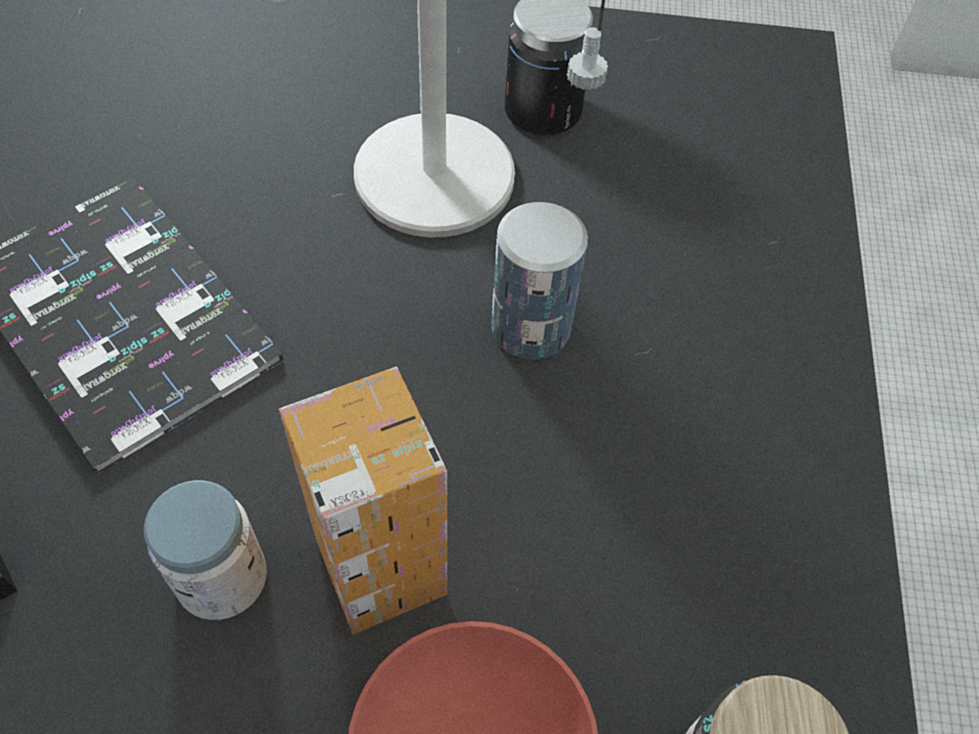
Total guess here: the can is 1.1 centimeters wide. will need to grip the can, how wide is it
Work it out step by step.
Distance from the camera ≈ 72.6 cm
Edge pixels: (495, 277), (579, 283)
Apparent size = √((579 − 495)² + (283 − 277)²) = 84 px
Focal length ≈ 980 px
Actual size = distance from the camera × apparent size ÷ focal length = 72.6 × 84 ÷ 980 = 6.2 cm
